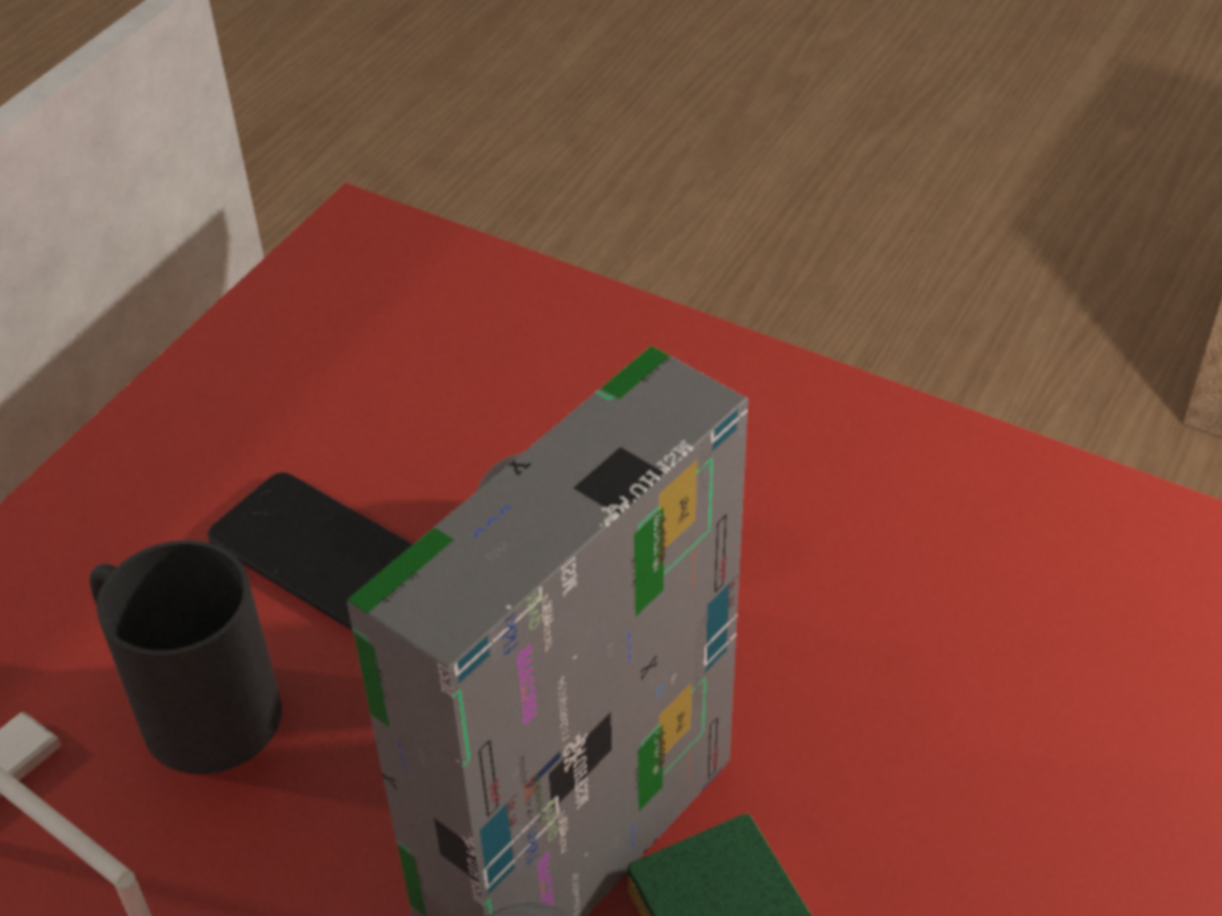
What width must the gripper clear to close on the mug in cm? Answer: 7.7
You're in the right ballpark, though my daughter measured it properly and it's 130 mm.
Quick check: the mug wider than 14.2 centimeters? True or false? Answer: false
